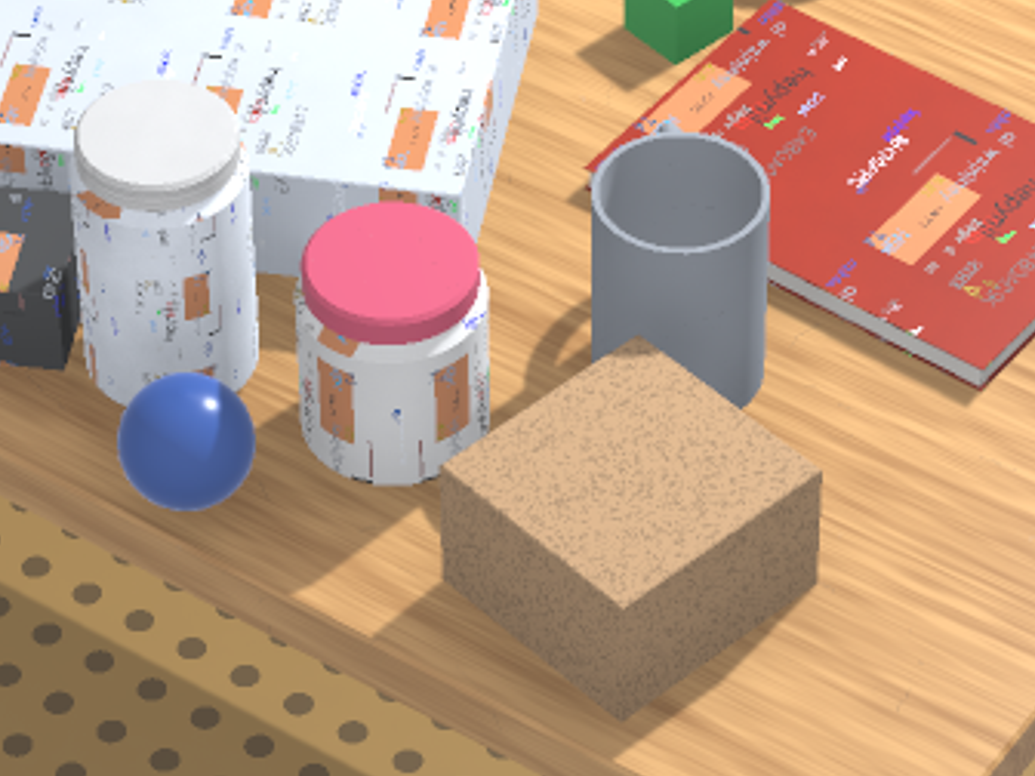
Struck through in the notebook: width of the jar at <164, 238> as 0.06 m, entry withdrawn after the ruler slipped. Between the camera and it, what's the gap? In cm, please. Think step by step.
True span ~ 7.1 cm
Endpoints: (78, 248), (250, 232)
Span in pixels = sqrt((250 - 78)**2 + (248 - 232)**2) = 173 px
Focal length ~ 5170 px
Distance = focal length * true span / span in pixels = 5170 * 7.1 / 173 = 212.2 cm
